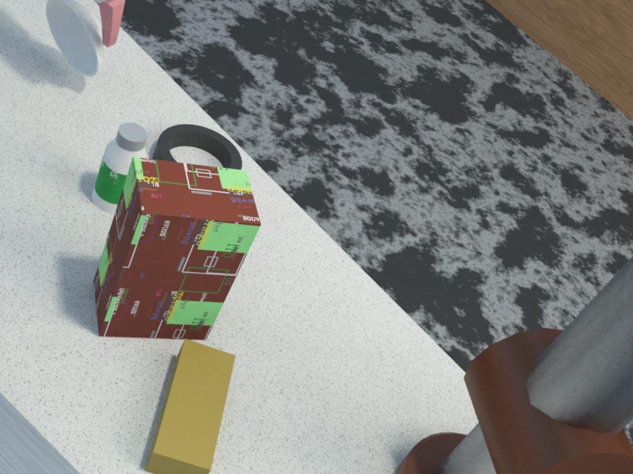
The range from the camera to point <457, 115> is 2.844m.
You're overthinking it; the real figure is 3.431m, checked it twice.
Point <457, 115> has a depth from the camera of 3.431m.
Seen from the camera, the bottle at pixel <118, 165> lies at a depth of 1.088m.
